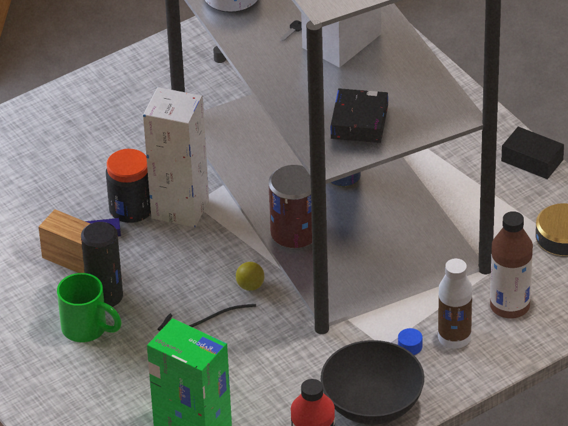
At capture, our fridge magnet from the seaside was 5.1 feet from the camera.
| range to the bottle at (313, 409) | 13.1 feet |
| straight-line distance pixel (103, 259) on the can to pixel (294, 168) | 1.1 feet |
